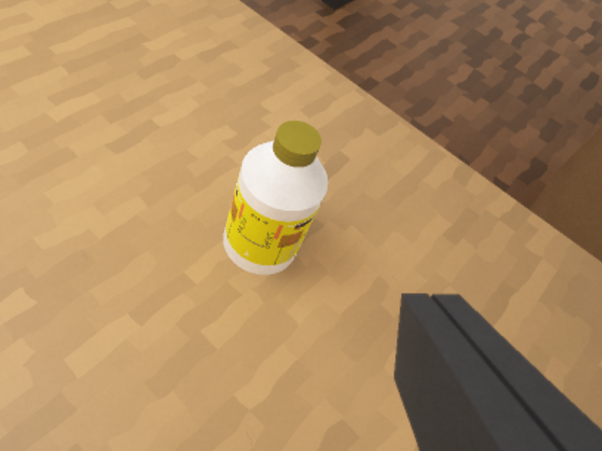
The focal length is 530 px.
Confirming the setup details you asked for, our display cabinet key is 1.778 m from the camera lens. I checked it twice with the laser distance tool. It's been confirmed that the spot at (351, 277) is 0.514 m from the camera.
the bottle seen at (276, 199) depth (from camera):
0.405 m
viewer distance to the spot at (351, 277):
0.514 m
